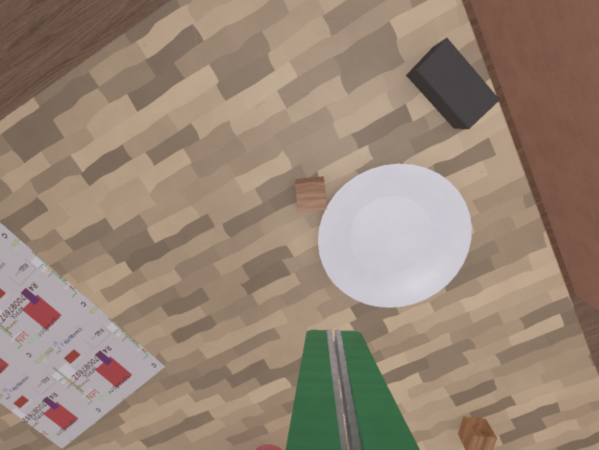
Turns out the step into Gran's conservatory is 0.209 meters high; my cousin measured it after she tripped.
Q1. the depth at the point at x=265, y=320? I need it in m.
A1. 0.373 meters.

